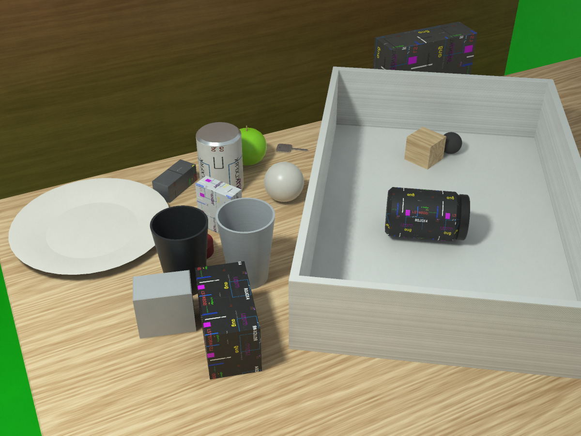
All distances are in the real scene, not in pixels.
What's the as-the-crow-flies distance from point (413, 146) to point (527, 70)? 49.4 cm
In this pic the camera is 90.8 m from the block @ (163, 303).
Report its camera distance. 90.8 m can't be right. It looks like about 90.8 cm.
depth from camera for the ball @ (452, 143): 127.2 cm
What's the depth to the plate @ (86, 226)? 112.6 cm
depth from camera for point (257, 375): 88.9 cm
